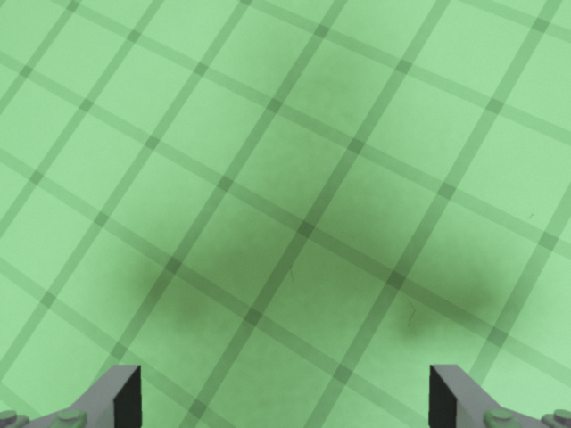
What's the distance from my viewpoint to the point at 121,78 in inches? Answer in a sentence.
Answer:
The camera is 10.6 inches from the point at 121,78.
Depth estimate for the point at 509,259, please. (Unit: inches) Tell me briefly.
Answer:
8.3 inches or so.
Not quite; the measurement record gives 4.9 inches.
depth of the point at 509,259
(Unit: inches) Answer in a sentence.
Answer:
It's 4.9 inches, as stated.
